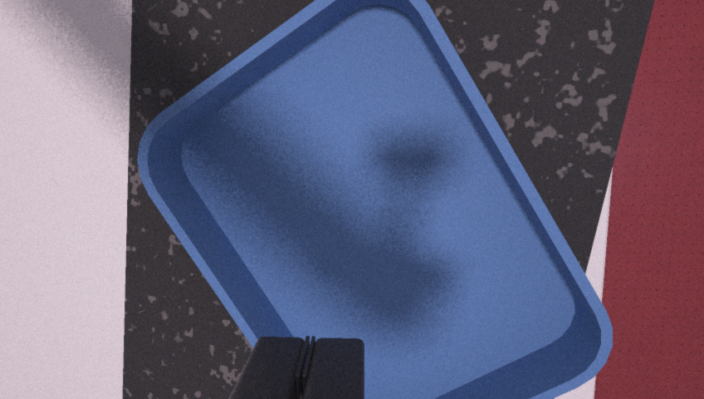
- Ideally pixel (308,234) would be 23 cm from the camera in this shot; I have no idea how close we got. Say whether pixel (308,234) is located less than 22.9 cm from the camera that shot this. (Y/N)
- N
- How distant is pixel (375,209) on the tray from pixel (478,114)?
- approx 9.4 cm
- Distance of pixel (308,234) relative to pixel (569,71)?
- ~19.4 cm
